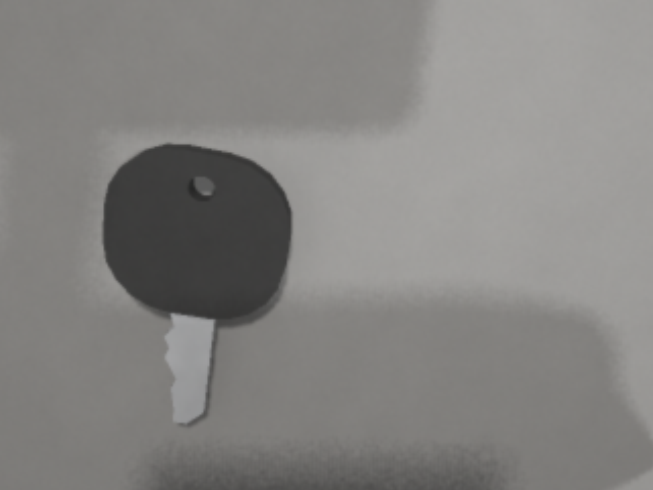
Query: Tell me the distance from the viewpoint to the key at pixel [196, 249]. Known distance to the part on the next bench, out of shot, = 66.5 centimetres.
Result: 8.9 centimetres
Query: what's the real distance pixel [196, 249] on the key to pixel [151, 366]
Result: 2.7 centimetres
